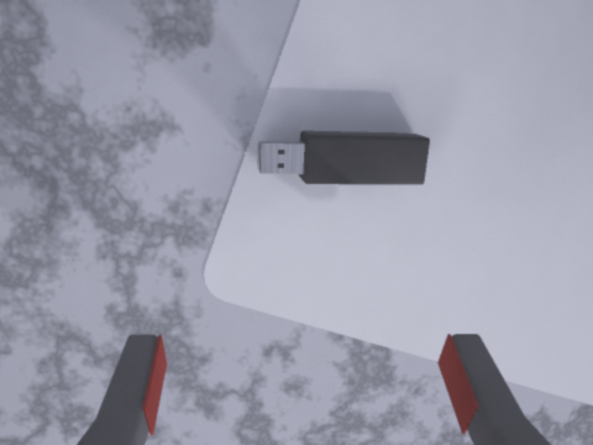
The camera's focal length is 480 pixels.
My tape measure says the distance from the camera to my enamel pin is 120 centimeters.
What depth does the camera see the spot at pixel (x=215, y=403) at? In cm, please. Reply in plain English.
15.7 centimeters.

